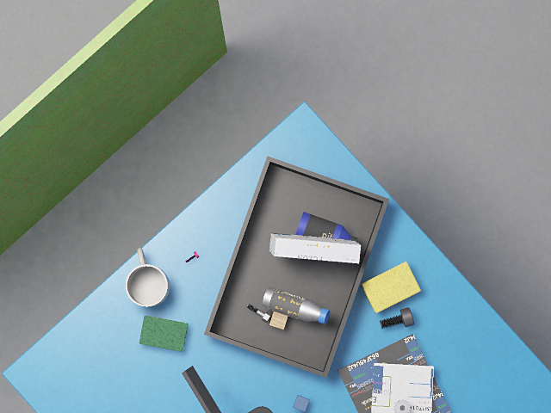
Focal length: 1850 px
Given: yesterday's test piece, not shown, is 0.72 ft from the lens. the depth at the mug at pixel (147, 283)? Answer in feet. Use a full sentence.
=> The camera is separated from the mug at pixel (147, 283) by 12.4 ft.
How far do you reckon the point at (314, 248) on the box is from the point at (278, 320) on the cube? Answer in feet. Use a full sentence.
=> The segment joining the point at (314, 248) on the box and the point at (278, 320) on the cube has a length of 0.7 ft.
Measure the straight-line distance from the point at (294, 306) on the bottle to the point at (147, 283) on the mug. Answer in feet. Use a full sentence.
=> Between the point at (294, 306) on the bottle and the point at (147, 283) on the mug, the distance is 1 ft.
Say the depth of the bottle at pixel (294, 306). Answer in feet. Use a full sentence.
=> Along the camera's viewing axis, the bottle at pixel (294, 306) is 12.2 ft out.
